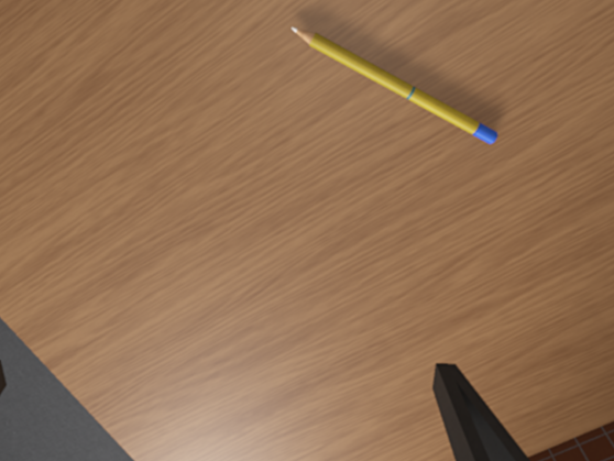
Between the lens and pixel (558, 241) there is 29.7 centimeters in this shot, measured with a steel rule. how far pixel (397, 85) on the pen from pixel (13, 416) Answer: 113.4 centimeters
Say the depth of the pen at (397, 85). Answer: 26.3 centimeters
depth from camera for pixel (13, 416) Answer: 111.5 centimeters
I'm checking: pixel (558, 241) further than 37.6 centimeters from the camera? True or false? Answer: false
